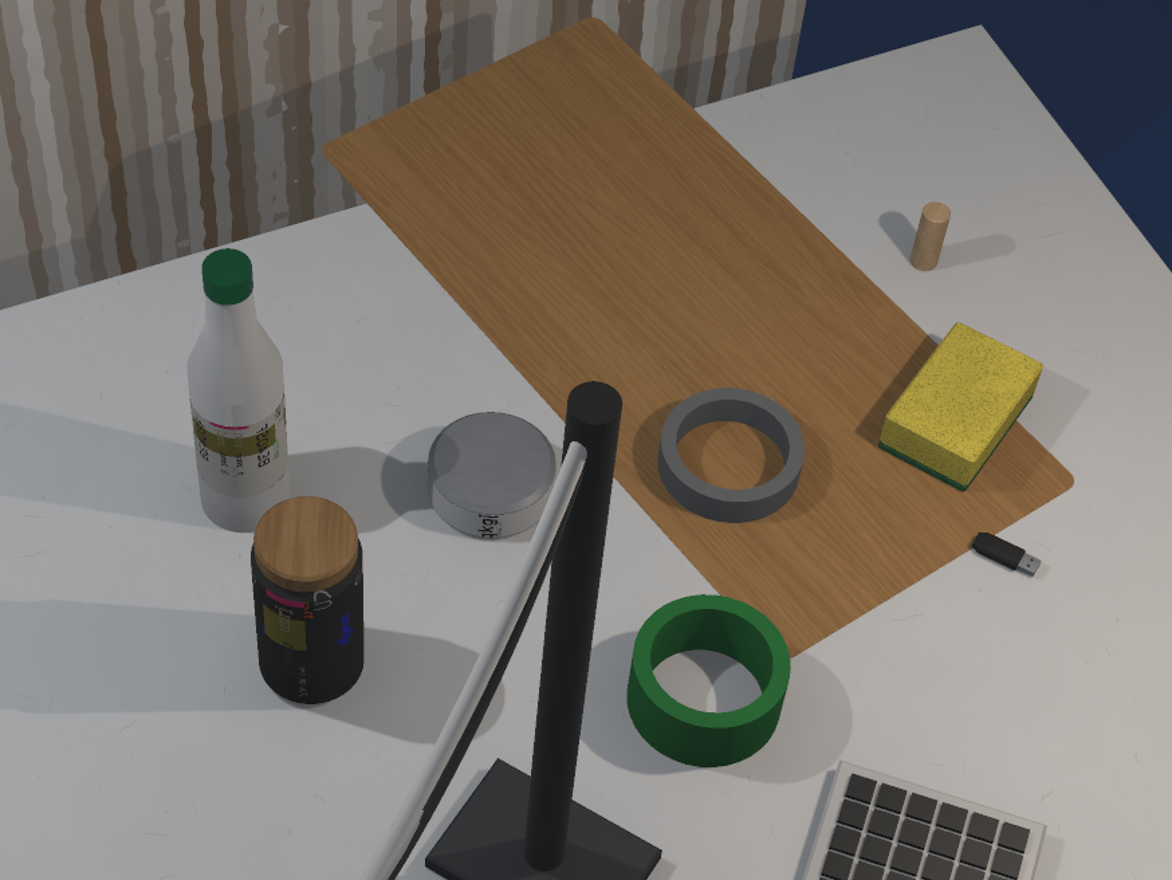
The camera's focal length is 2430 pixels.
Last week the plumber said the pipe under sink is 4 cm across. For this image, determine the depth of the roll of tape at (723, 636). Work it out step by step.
Actual span ≈ 9.5 cm
Edges: (631, 665), (784, 696)
Span in pixels = √((784 - 631)² + (696 - 665)²) = 156 px
Distance from the camera = focal length × actual span / span in pixels = 2430 × 9.5 / 156 = 148.0 cm
